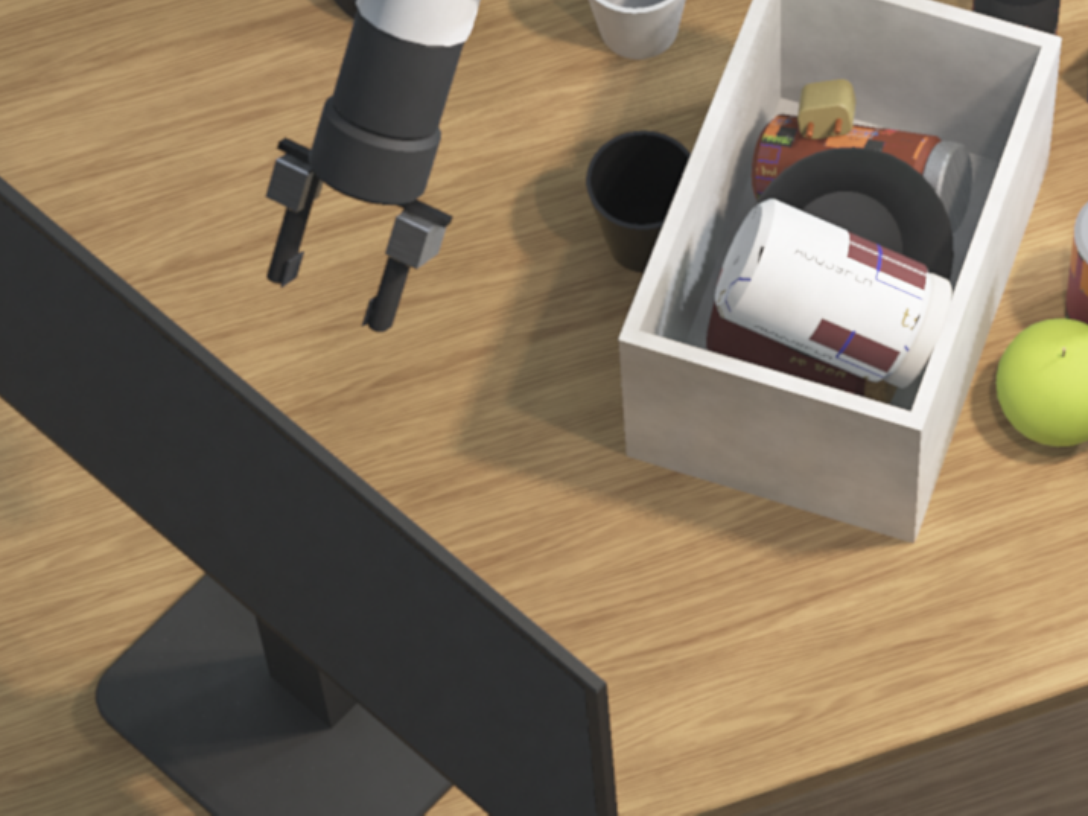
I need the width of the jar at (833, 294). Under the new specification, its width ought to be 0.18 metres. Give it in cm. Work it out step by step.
Depth ≈ 288.1 cm
Endpoints: (808, 354), (859, 236)
Span in pixels = sqrt((859 - 808)^2 + (354 - 236)^2) = 129 px
Focal length ≈ 4580 px
Physical span = depth * span in pixels / focal length = 288.1 * 129 / 4580 = 8.1 cm
